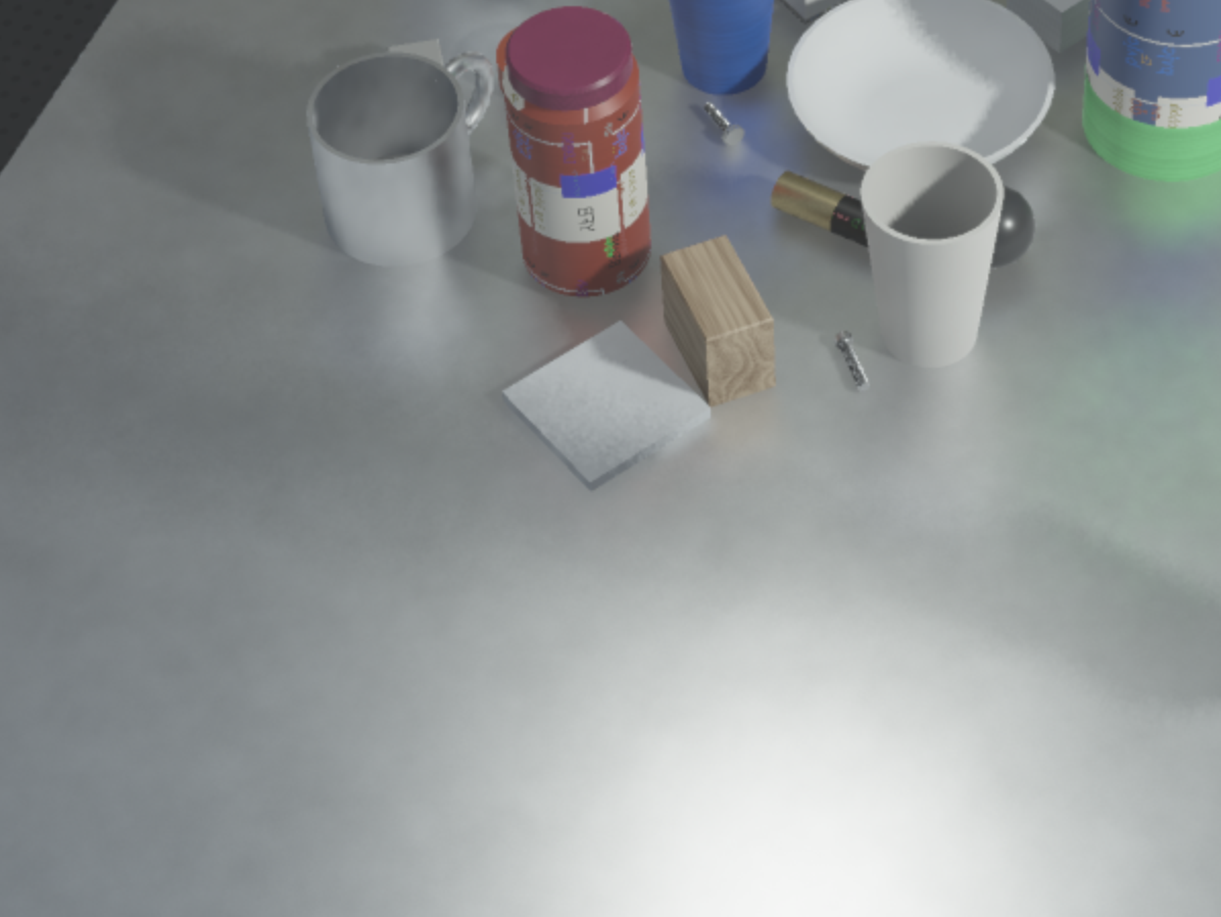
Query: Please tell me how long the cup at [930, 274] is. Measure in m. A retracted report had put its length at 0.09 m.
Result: 0.11 m.
